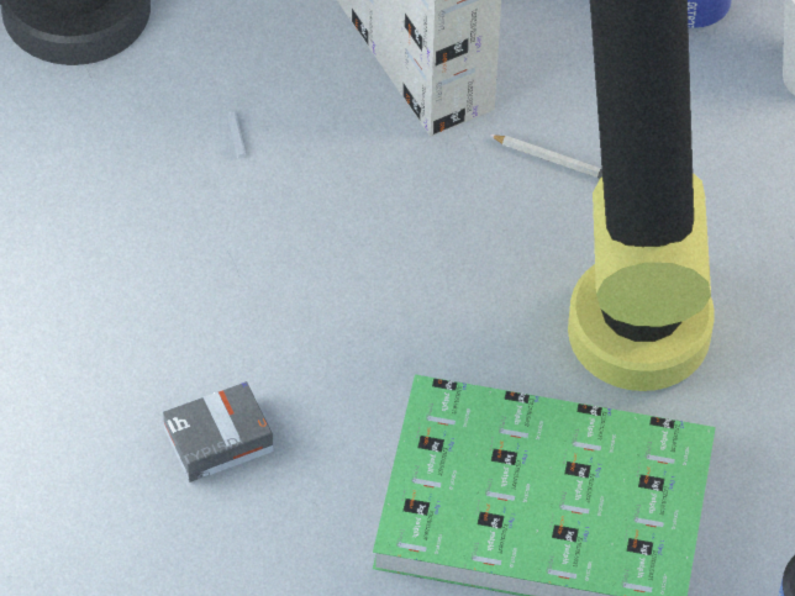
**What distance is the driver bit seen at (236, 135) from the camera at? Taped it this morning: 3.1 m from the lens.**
3.1 m

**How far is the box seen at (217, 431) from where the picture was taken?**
2.9 m

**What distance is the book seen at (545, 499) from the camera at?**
2.8 m

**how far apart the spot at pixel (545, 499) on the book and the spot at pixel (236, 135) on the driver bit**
0.5 m

